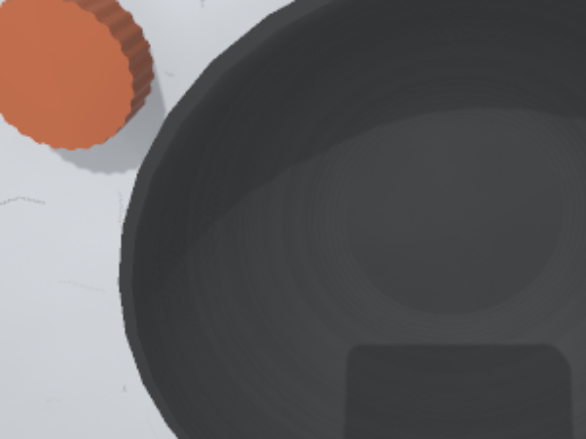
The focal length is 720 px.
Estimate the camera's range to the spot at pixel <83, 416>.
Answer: 27.2 cm.
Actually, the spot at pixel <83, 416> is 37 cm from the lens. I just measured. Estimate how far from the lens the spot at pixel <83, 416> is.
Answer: 37 cm.
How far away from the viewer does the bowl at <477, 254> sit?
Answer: 30 cm.
